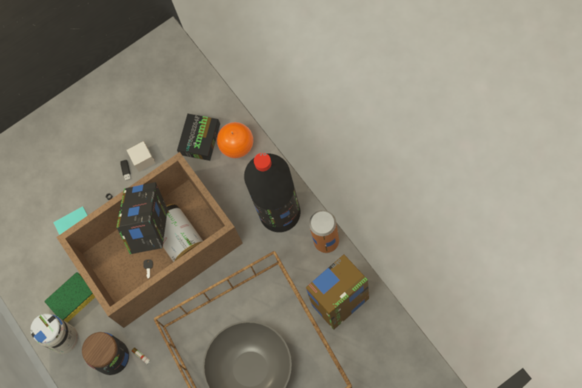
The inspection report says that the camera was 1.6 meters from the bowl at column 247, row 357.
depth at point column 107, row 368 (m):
1.55
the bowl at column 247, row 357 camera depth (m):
1.6
